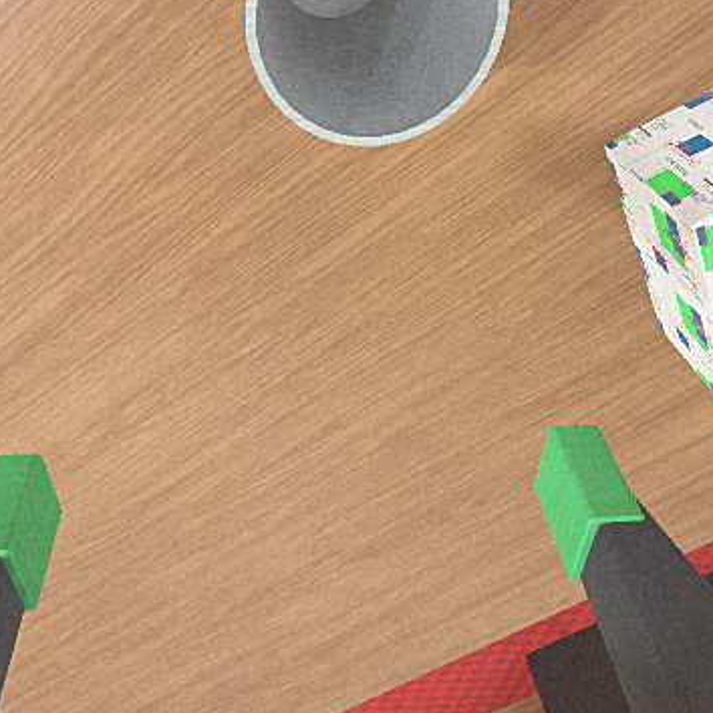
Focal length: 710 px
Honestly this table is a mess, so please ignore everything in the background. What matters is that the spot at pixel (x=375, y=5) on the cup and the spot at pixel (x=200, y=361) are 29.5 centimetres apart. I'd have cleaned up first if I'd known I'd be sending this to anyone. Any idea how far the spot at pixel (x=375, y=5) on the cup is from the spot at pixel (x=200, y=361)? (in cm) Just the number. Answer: 29.5
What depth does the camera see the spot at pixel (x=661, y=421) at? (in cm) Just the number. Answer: 68.7
